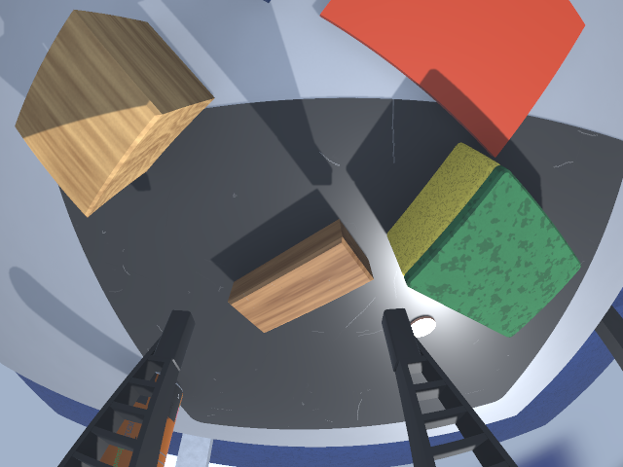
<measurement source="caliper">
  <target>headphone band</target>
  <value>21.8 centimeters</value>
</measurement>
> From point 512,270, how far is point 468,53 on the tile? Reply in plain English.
Around 9.6 centimeters.
